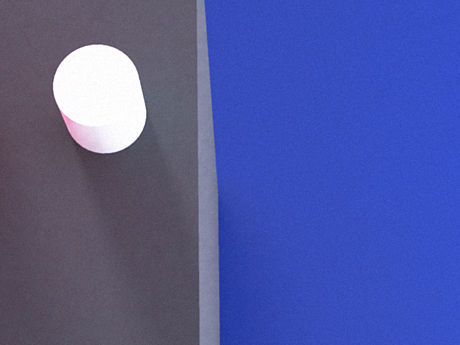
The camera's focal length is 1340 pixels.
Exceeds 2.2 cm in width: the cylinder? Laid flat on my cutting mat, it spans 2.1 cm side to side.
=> No.
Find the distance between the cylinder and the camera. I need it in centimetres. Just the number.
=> 33.9
